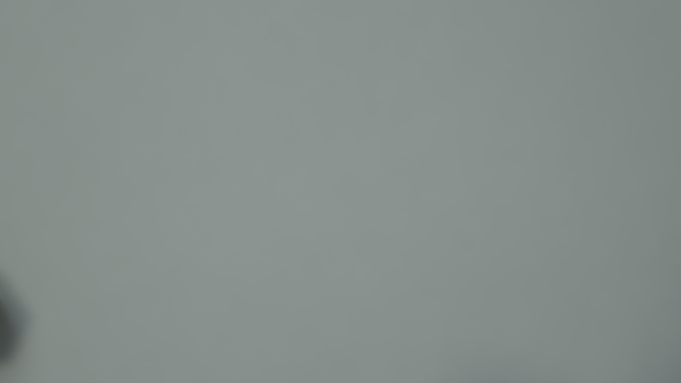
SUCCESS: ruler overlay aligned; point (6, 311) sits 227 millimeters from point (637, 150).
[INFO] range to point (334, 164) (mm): 204
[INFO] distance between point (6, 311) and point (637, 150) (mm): 227
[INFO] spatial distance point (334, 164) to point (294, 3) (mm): 55
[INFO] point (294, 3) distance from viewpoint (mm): 199
